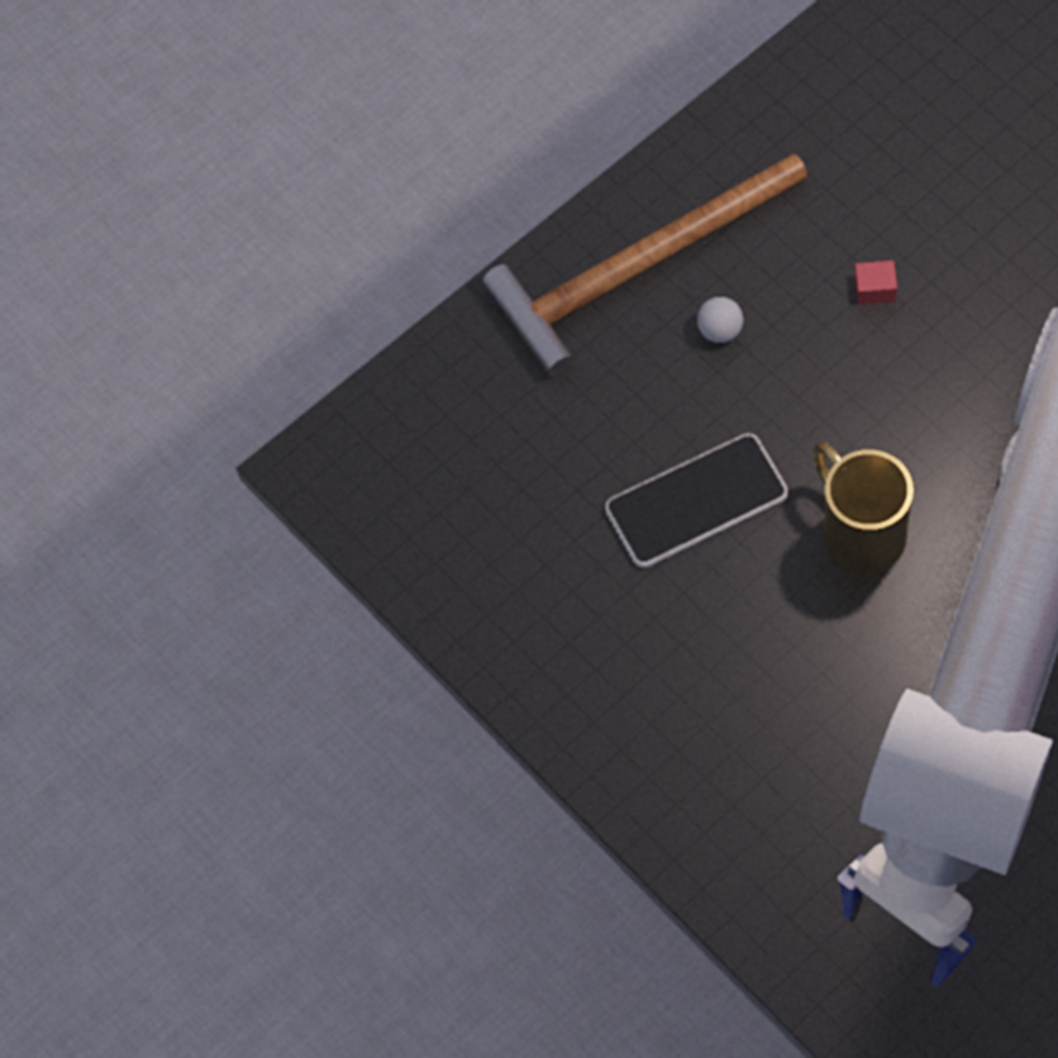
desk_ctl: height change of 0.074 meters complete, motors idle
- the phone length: 0.14 meters.
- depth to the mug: 2.3 meters.
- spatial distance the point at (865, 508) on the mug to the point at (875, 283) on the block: 0.21 meters.
